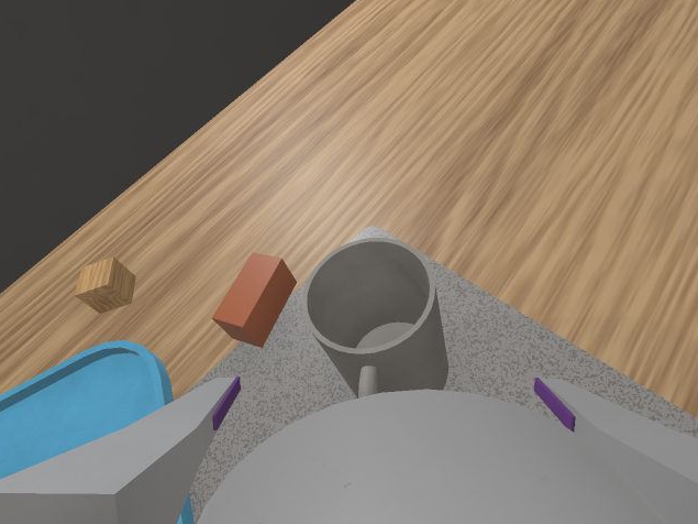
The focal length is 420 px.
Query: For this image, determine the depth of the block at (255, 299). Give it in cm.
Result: 34.7 centimeters
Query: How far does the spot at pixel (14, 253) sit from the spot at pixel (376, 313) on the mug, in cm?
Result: 50 centimeters
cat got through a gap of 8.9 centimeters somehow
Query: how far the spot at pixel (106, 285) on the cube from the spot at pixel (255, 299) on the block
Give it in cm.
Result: 17.3 centimeters
